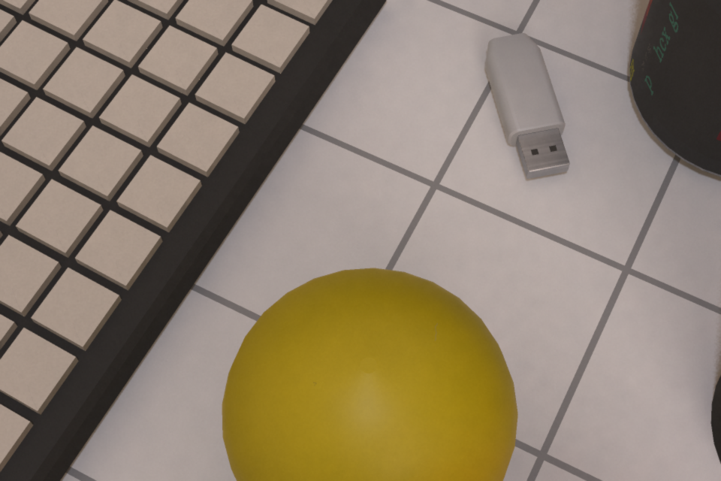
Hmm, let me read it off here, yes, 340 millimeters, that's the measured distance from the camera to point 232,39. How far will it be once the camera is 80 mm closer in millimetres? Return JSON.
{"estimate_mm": 260}
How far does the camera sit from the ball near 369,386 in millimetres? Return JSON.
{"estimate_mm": 238}
